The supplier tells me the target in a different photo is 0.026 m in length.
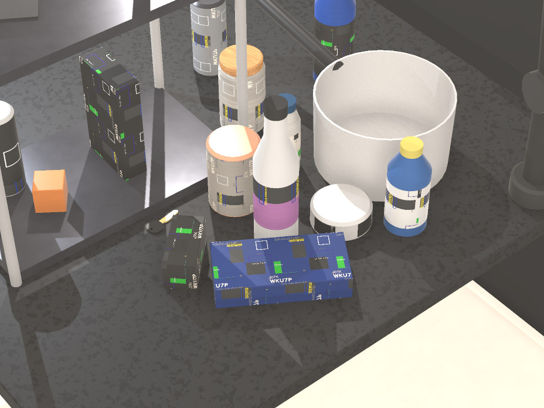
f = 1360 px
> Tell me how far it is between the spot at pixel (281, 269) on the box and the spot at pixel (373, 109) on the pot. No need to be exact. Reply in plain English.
0.4 m
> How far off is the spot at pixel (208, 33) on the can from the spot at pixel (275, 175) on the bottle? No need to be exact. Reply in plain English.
The distance is about 0.4 m.
